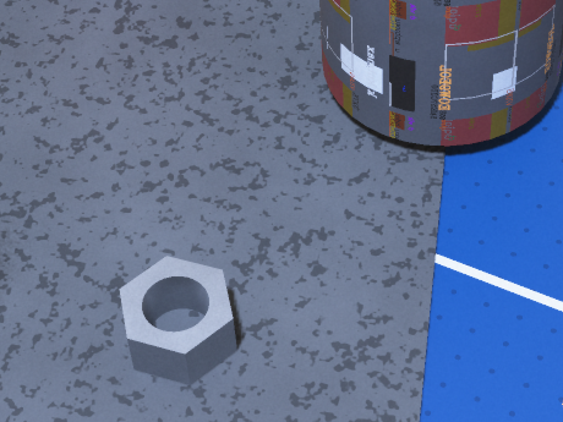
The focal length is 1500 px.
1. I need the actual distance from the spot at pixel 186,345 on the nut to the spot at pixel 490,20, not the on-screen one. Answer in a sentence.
The Euclidean distance from the spot at pixel 186,345 on the nut to the spot at pixel 490,20 measures 13.5 centimetres.
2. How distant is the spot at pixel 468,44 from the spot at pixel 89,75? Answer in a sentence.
The spot at pixel 89,75 and the spot at pixel 468,44 are 14.7 centimetres apart.
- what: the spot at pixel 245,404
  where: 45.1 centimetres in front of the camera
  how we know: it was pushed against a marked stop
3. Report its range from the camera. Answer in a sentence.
Measured from the camera, the spot at pixel 245,404 is 45.1 centimetres away.
